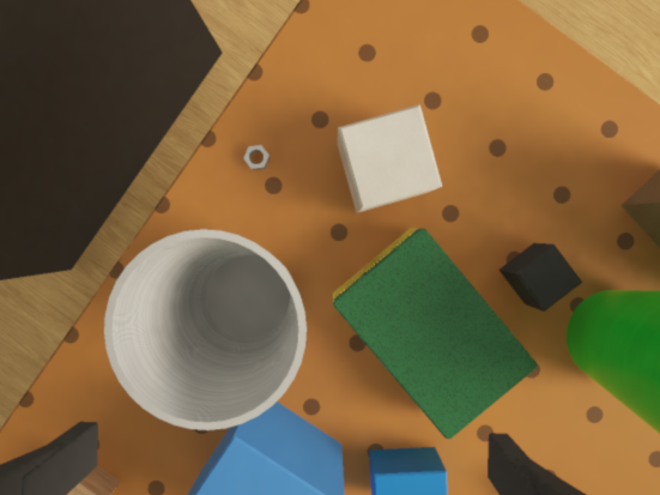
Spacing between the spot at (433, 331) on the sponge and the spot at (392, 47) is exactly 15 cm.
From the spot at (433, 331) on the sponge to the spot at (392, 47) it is 15 cm.
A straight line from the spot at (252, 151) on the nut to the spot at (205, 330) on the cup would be 9.5 cm long.
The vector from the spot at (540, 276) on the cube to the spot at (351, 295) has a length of 9.4 cm.
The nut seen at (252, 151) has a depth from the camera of 22.7 cm.
